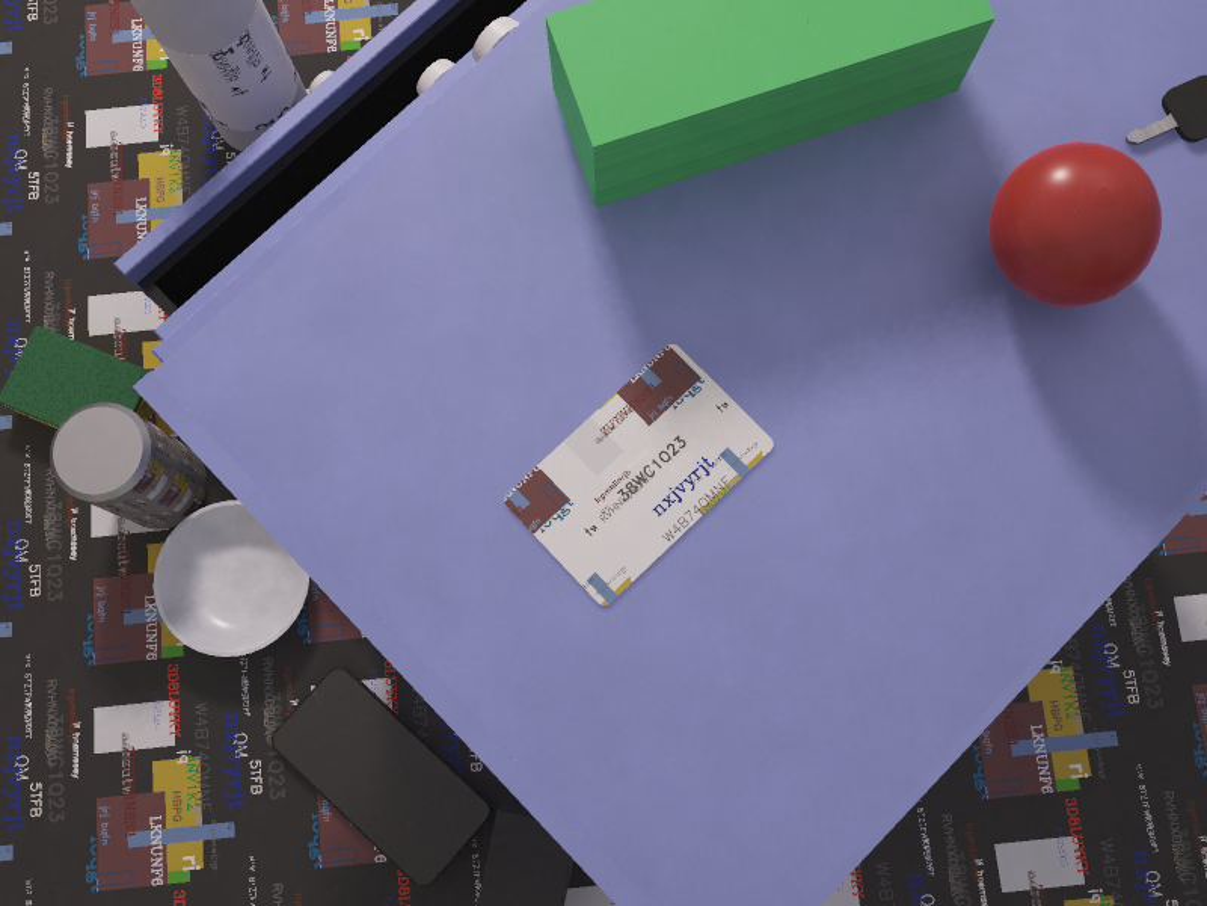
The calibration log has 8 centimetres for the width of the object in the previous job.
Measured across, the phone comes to 7 centimetres.
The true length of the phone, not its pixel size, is 15 centimetres.
